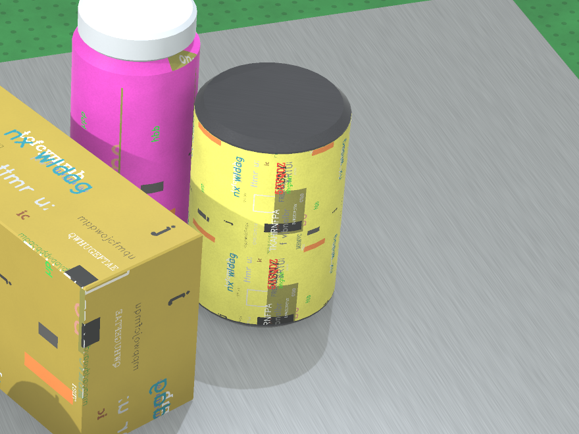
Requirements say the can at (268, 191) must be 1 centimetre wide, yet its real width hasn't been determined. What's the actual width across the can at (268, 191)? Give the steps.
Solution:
Distance from the camera ≈ 122.3 cm
Opposite edges: (189, 187), (342, 202)
Size in the image = sqrt((342 - 189)^2 + (202 - 187)^2) = 154 px
Focal length ≈ 2580 px
Real size = distance from the camera * size in the image / focal length = 122.3 * 154 / 2580 = 7.3 cm
